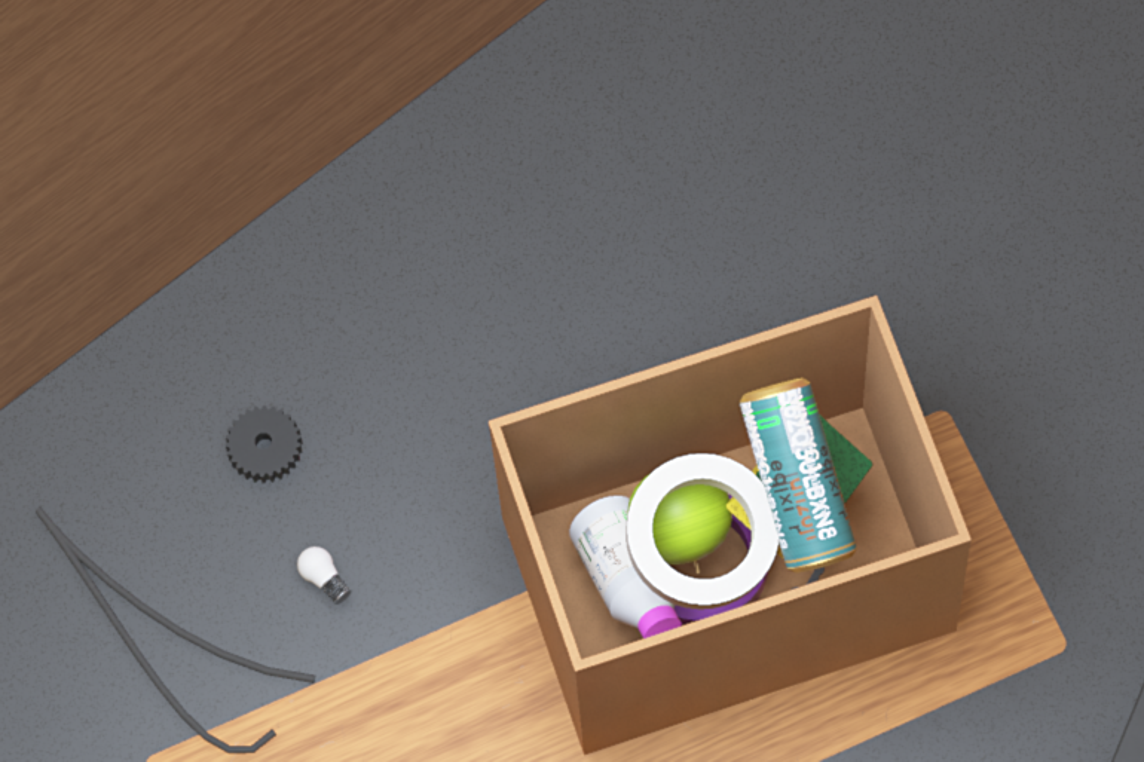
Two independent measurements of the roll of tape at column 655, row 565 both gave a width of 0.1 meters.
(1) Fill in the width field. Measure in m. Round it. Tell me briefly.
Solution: 0.1 meters
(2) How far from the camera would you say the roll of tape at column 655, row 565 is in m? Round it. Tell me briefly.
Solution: That's 3 meters.
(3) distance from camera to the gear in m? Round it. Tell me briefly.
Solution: Depth: 3.2 meters.
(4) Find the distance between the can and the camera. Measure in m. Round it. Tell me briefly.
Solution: 3 meters from the camera.
